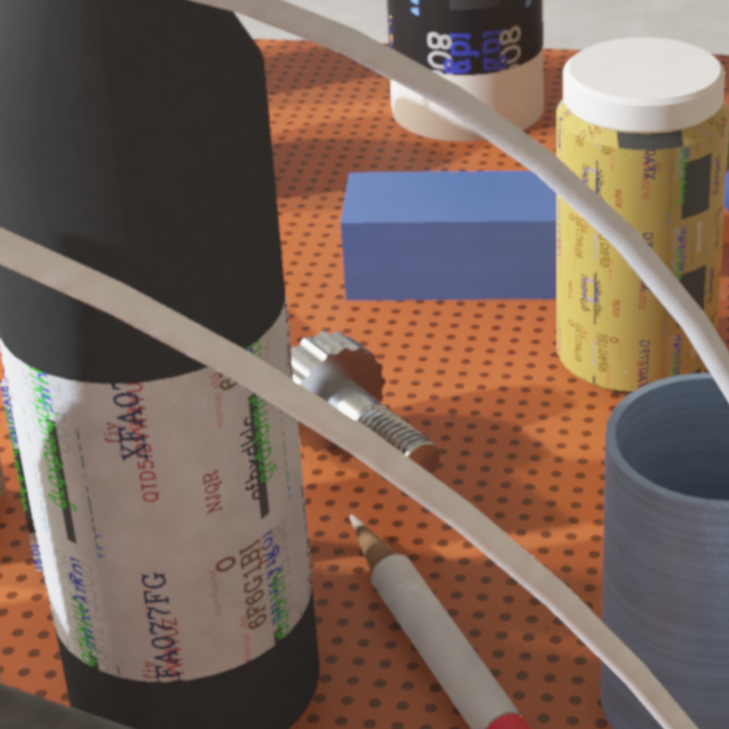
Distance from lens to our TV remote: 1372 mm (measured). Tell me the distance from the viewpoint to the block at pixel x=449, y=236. 814 mm.
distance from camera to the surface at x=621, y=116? 684 mm.
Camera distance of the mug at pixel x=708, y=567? 528 mm.
